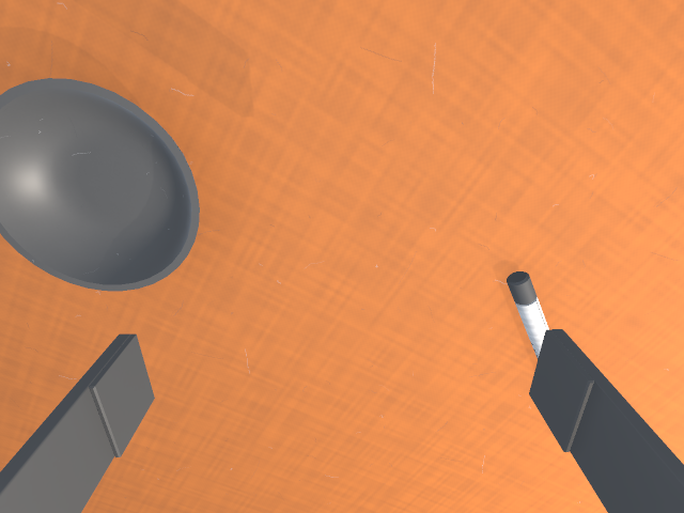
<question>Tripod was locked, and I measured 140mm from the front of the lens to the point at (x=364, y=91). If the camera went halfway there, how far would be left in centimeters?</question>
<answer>7</answer>
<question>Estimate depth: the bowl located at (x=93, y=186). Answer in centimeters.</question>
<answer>14.8</answer>
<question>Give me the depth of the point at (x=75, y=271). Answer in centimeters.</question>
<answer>14.6</answer>
